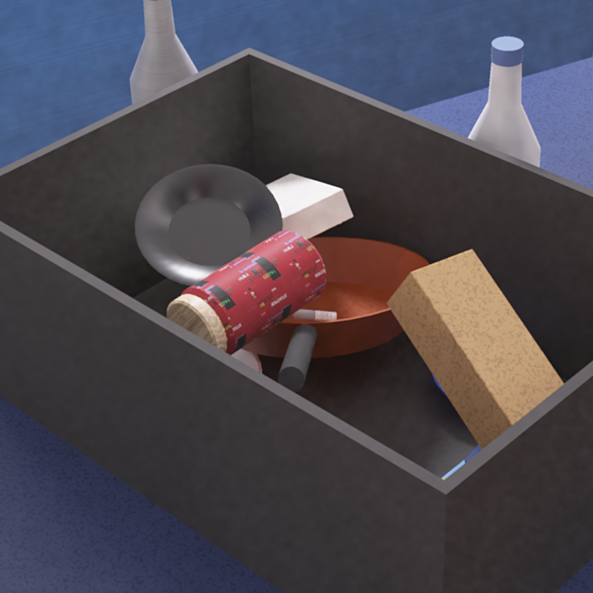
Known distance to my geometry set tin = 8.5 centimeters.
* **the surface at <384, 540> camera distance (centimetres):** 113.2
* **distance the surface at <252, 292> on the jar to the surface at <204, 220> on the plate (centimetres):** 16.3
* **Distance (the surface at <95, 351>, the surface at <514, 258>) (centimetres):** 42.4
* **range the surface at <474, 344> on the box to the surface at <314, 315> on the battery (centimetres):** 25.3
